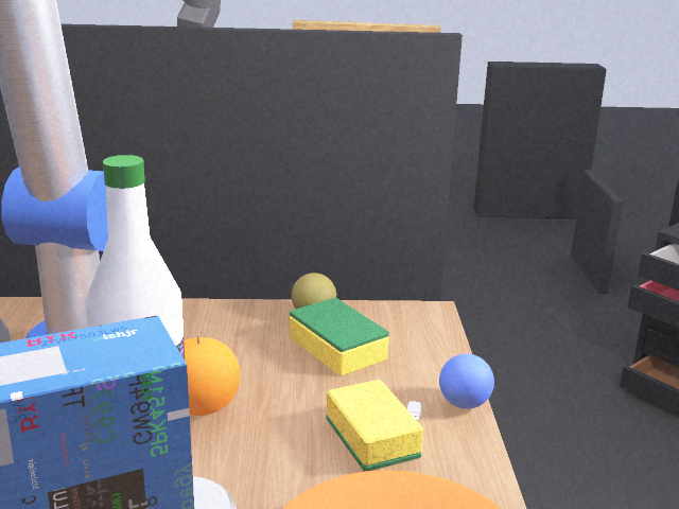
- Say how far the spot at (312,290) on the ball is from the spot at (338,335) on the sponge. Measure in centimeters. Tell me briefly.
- I'd say 10 cm.
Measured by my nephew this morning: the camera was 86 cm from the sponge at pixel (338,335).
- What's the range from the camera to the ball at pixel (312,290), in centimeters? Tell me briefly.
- It's 94 cm away.
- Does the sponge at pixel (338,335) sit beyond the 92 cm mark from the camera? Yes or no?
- No
